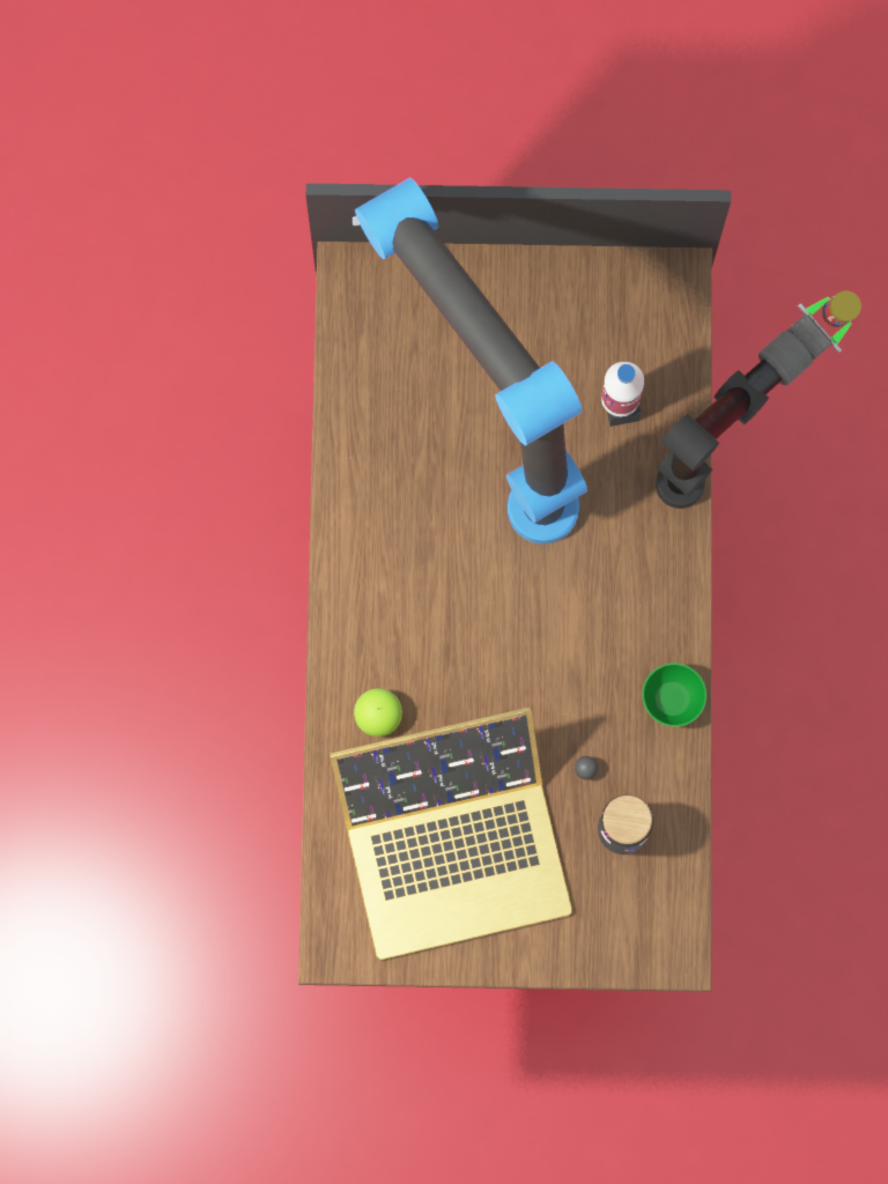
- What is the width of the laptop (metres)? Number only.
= 0.33
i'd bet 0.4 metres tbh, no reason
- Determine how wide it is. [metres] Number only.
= 0.33
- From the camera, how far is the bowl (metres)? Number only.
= 5.31
